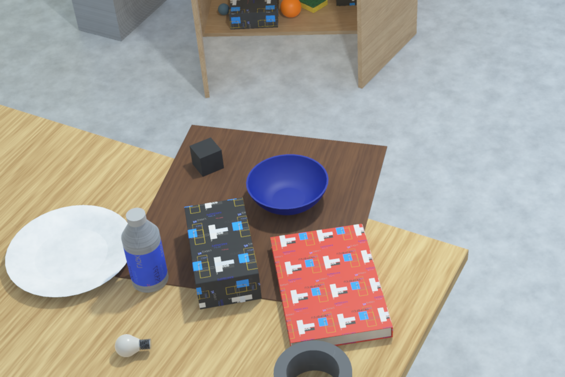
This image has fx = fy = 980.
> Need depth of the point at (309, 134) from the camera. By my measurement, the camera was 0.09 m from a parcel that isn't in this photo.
2.87 m
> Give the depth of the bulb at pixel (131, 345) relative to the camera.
1.48 m
